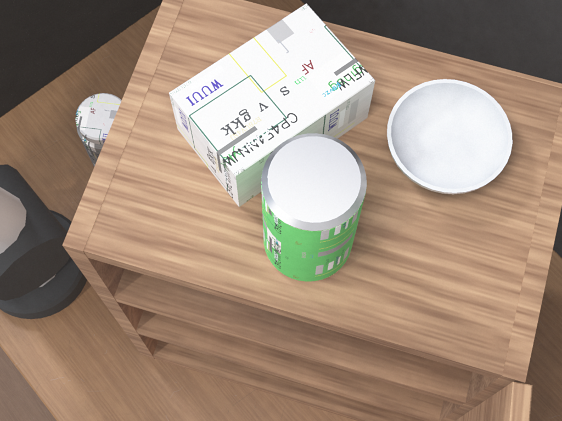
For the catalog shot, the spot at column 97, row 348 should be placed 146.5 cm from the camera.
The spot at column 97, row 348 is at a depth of 105.8 cm.
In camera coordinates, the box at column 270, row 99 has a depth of 63.9 cm.
